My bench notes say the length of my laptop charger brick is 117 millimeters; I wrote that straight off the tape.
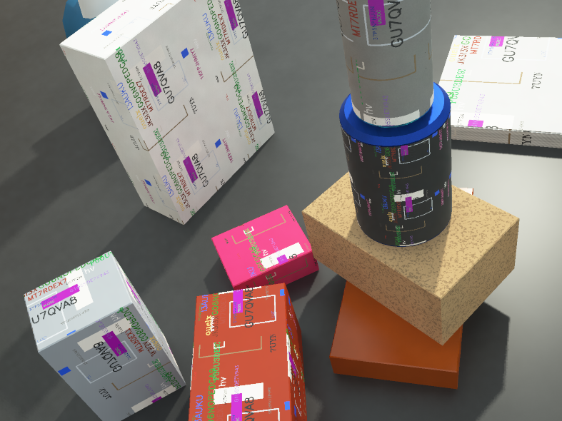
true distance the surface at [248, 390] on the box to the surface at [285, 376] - 28 millimeters.
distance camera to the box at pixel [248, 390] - 453 millimeters.
